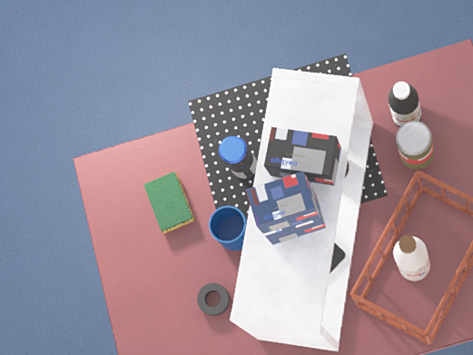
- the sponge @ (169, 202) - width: 7 cm
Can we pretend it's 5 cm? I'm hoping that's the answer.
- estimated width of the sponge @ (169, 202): 7 cm
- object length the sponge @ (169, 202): 11 cm
